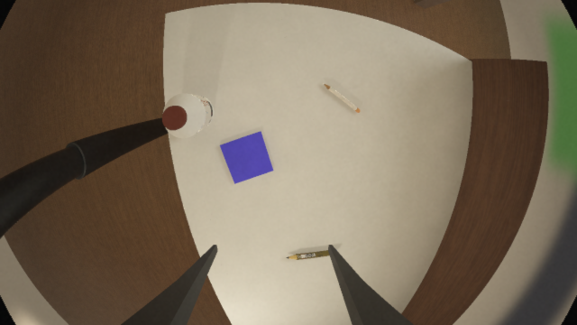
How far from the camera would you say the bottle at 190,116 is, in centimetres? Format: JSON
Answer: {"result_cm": 22.7}
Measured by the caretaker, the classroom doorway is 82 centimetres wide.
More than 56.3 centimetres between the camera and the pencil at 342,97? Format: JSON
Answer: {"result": false}
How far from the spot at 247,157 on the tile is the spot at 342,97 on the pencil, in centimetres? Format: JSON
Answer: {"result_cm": 22.4}
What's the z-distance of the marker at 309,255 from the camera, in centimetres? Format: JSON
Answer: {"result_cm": 47.2}
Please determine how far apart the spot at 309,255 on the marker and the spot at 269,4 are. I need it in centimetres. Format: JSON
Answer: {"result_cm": 58}
